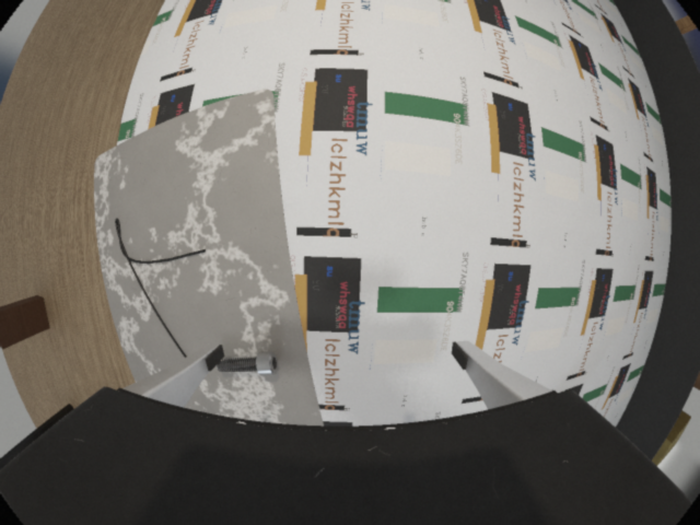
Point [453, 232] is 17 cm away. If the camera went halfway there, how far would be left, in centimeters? 8.5 cm
